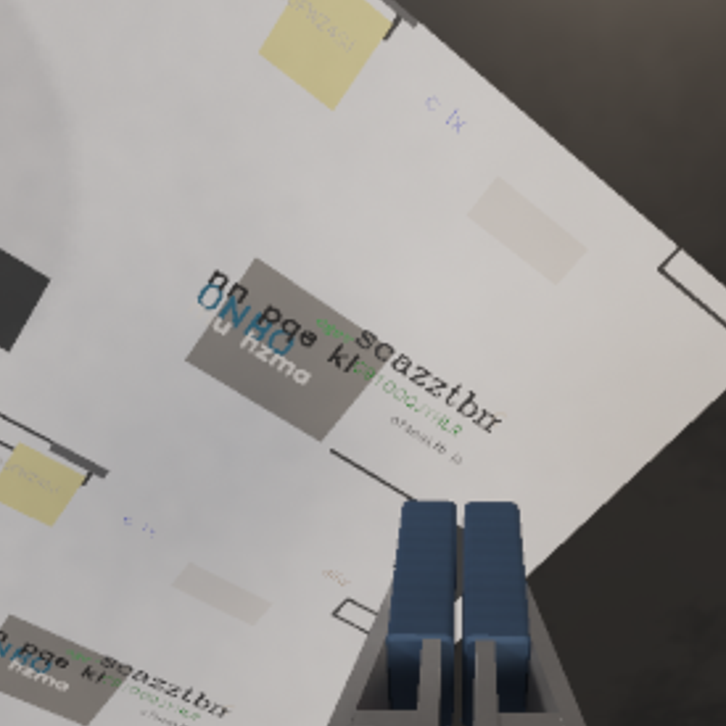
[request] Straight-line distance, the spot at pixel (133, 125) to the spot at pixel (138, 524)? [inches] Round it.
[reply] Approx. 5 in.
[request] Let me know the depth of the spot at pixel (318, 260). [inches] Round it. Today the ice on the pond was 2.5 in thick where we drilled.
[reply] Approx. 8 in.
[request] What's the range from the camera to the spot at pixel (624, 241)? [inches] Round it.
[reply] Approx. 8 in.
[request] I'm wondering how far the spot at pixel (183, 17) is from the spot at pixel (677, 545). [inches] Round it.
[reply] Approx. 8 in.
